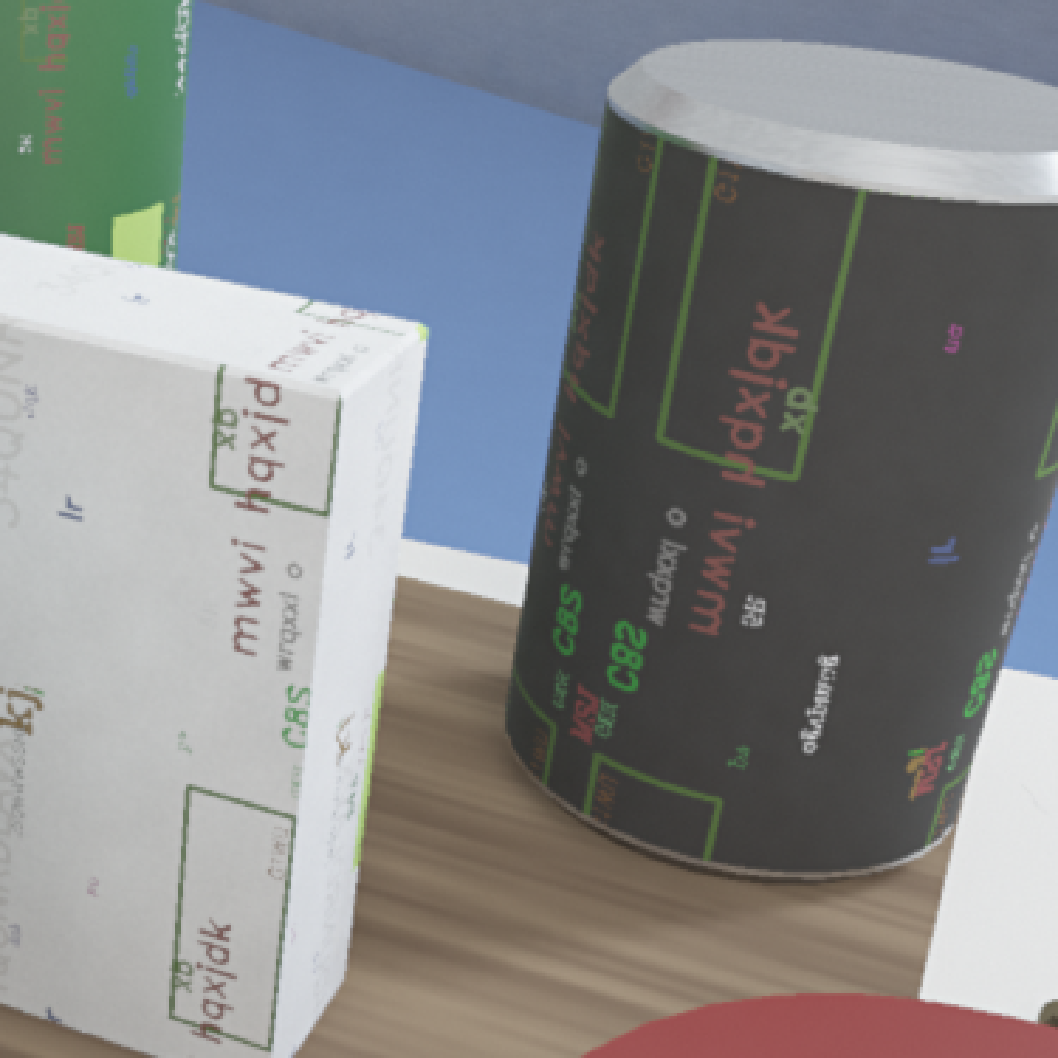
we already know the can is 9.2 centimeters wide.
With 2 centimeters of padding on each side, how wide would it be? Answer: Going by the figure you gave, it's 13.2 centimeters.
